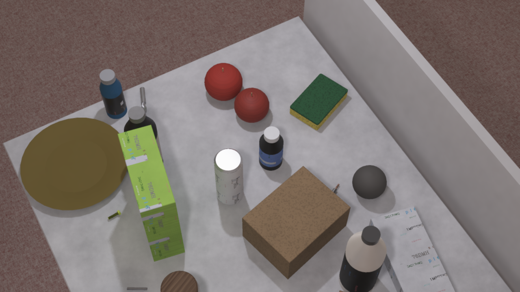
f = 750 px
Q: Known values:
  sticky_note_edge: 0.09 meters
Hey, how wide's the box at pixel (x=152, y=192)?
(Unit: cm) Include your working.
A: Depth ≈ 125.0 cm
Edge pixels: (135, 197), (170, 187)
Size in pixels = √((170 − 135)² + (197 − 187)²) = 36 px
Physical size = depth × size in pixels / focal length = 125.0 × 36 / 750 = 6.0 cm
